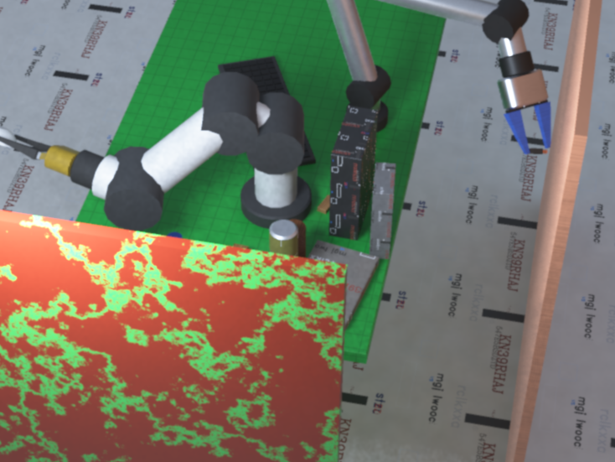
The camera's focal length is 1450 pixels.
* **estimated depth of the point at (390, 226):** 2.77 m
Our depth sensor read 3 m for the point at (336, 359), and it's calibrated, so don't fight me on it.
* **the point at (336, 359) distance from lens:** 3 m
